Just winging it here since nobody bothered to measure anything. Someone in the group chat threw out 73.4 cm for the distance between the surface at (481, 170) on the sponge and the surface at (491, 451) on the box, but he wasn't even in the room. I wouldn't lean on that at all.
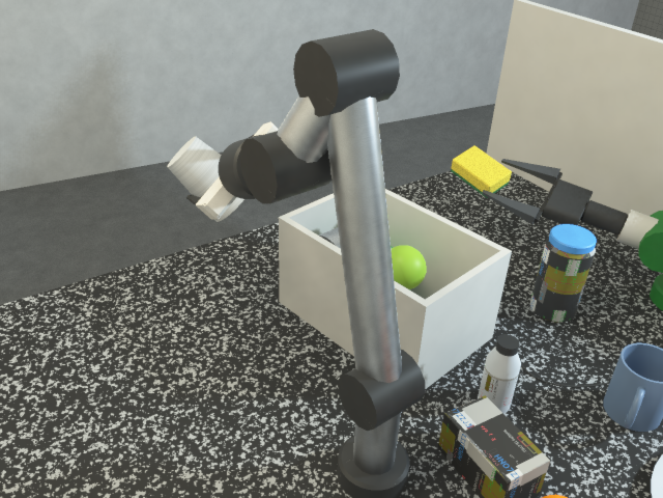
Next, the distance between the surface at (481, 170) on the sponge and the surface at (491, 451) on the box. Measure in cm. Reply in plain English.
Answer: A straight line from the surface at (481, 170) on the sponge to the surface at (491, 451) on the box would be 56.4cm long.
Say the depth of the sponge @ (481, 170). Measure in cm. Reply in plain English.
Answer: The camera is separated from the sponge @ (481, 170) by 119.4cm.
